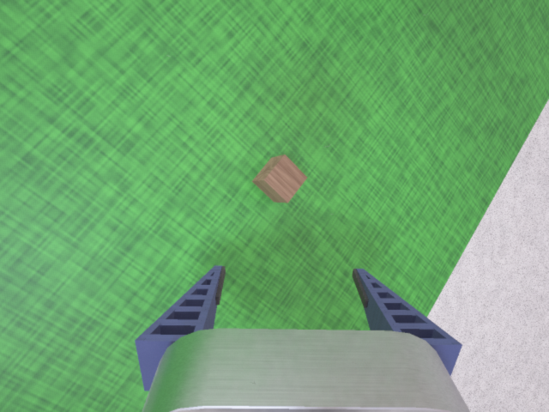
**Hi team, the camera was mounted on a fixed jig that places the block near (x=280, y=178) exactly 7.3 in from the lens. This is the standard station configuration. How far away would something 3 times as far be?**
21.9 in

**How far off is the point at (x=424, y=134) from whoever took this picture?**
10.1 in

